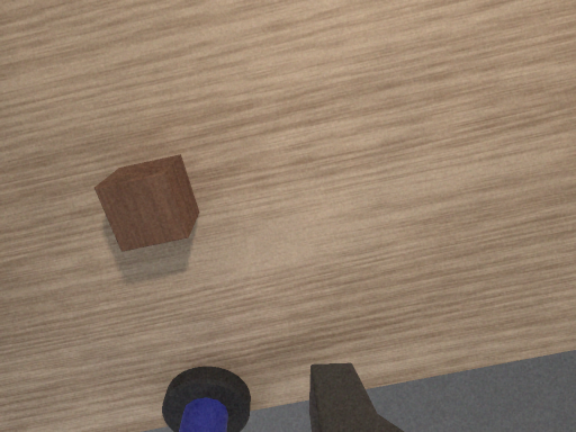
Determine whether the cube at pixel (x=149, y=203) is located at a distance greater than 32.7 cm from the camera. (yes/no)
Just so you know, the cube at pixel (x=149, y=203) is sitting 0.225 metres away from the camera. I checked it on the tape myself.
no
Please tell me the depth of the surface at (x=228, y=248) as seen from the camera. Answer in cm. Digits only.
28.5
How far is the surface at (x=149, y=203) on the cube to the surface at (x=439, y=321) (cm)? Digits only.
23.9
